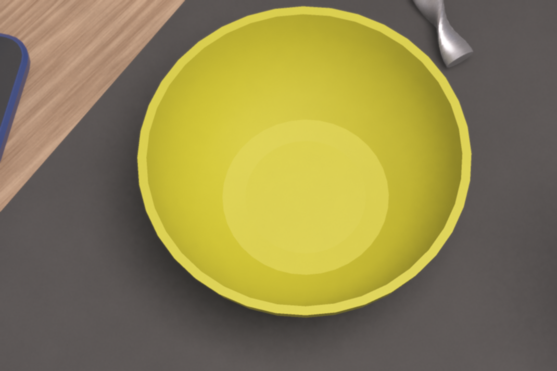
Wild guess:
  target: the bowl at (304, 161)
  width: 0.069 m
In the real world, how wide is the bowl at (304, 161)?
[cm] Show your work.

Depth ≈ 56.0 cm
Edge pixels: (191, 273), (417, 47)
Size in pixels = √((417 − 191)² + (273 − 47)²) = 320 px
Focal length ≈ 1660 px
Real size = depth × size in pixels ÷ focal length = 56.0 × 320 ÷ 1660 = 10.8 cm
